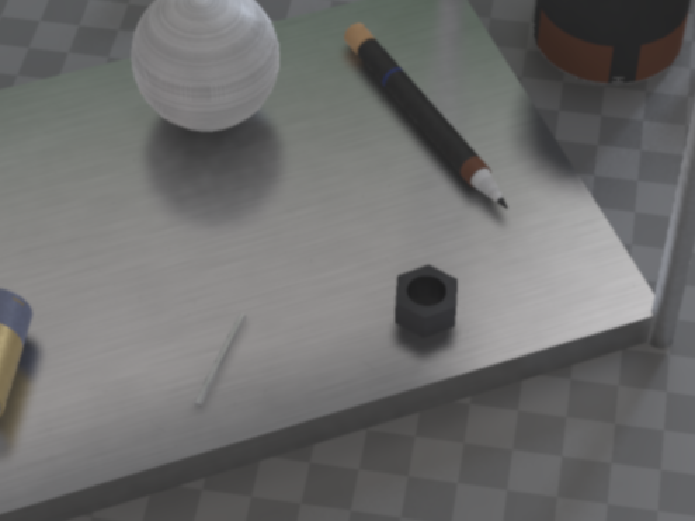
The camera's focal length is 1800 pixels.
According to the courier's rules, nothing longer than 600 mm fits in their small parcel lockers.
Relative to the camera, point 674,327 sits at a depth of 765 mm.
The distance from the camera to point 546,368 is 761 mm.
